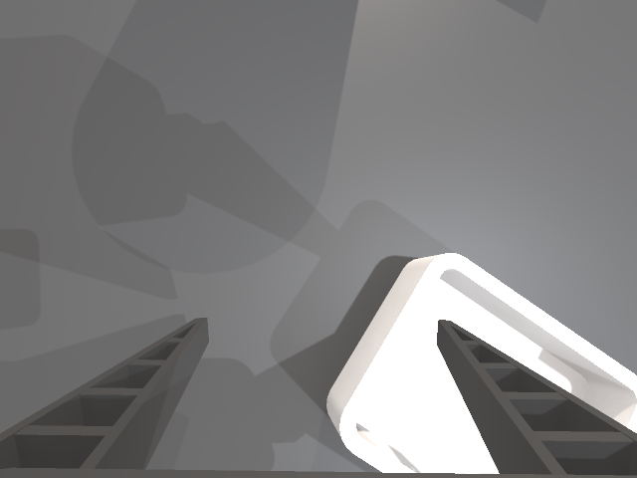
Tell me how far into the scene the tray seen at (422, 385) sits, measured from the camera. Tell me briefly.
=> Roughly 14.8 centimeters.
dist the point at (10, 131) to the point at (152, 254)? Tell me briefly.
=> approx 6.6 centimeters
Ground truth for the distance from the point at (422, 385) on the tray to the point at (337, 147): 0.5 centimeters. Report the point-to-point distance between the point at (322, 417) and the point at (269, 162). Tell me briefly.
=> 9.7 centimeters
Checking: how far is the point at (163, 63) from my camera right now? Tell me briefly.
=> Maybe 15.2 centimeters.
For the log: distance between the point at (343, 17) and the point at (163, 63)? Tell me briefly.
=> Somewhere around 7.6 centimeters.
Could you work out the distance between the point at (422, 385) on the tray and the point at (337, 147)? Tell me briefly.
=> About 9.7 centimeters, going by the photo. Is 0.5 centimeters a typo?
